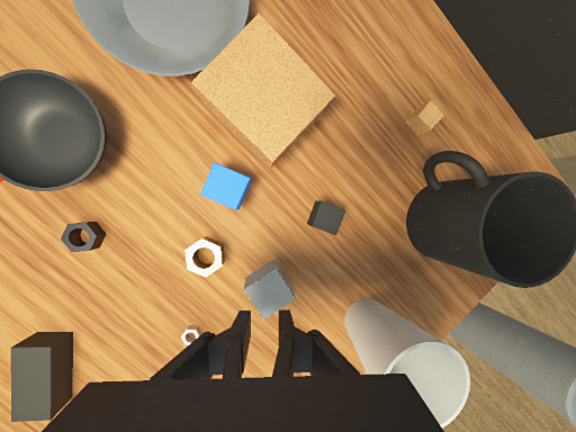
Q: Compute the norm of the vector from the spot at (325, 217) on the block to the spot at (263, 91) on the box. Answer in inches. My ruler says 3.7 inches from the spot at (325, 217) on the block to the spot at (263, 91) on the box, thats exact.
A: 3.7 inches, going by the figure you gave.
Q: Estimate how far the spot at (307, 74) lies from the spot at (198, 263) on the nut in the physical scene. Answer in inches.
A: 6 inches
